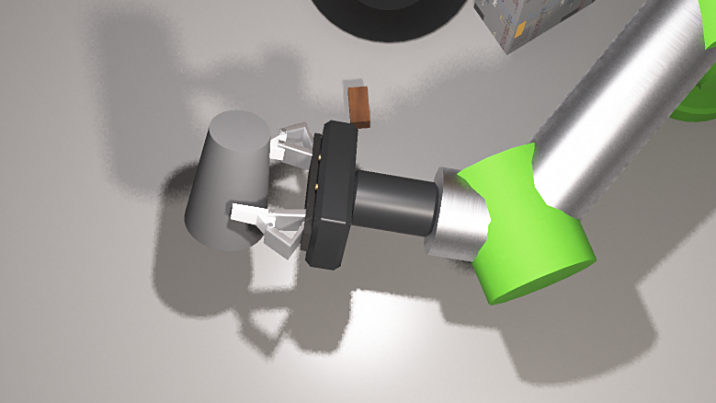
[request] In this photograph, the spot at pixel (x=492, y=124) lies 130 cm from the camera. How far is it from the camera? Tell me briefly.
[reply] The depth of the spot at pixel (x=492, y=124) is 130 cm.
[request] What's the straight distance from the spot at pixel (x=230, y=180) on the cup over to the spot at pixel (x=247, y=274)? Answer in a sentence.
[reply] The spot at pixel (x=230, y=180) on the cup and the spot at pixel (x=247, y=274) are 24.7 cm apart.
